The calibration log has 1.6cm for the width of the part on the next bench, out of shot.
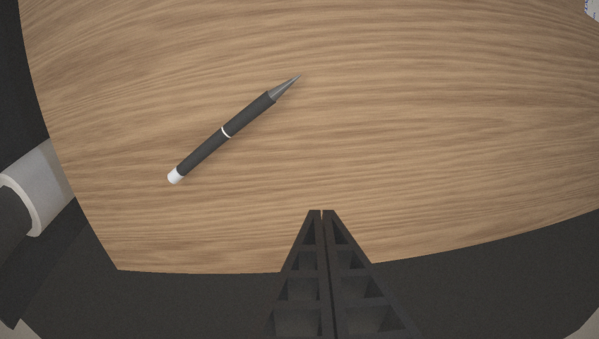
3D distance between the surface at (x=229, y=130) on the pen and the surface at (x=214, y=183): 5.3cm
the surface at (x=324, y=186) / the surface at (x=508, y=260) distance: 184.8cm
